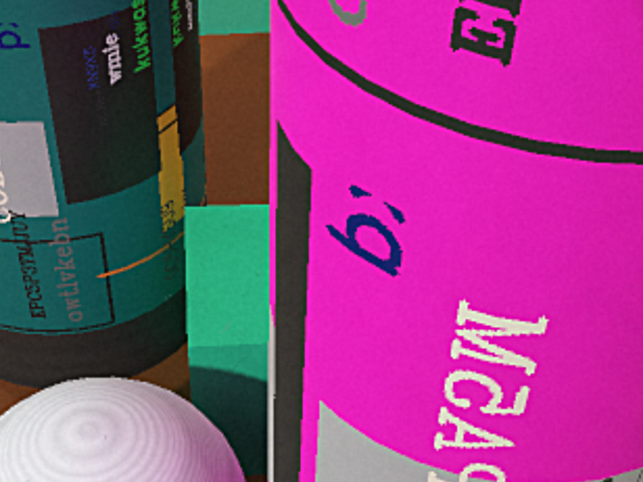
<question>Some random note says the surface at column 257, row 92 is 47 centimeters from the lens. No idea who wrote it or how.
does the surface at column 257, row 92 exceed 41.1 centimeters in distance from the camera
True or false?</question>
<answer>False</answer>
